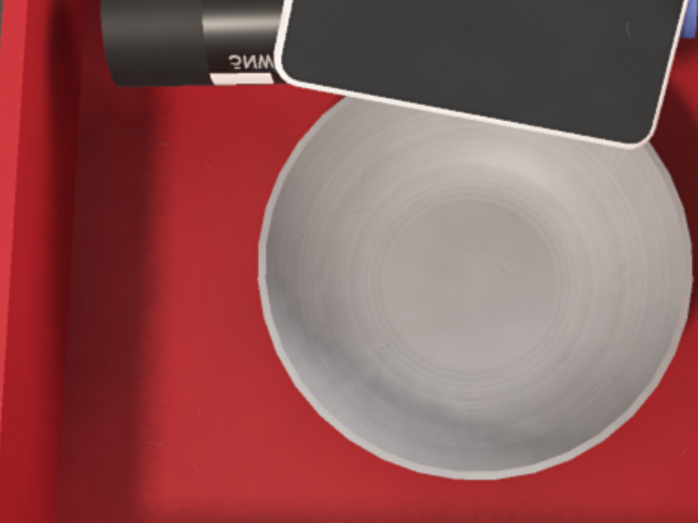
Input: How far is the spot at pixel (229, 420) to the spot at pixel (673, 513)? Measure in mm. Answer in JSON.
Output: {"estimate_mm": 189}
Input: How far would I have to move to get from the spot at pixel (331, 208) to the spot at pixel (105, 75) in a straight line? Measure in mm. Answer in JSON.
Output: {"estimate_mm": 121}
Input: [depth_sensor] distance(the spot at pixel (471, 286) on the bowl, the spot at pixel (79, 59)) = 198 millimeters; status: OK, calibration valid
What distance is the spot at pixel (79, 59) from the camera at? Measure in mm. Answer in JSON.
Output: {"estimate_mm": 794}
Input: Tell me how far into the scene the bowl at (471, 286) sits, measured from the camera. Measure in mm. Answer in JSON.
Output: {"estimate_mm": 770}
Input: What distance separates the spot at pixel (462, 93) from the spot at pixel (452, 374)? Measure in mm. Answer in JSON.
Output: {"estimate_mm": 131}
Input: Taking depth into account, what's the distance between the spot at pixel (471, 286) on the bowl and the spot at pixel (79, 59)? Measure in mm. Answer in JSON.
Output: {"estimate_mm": 198}
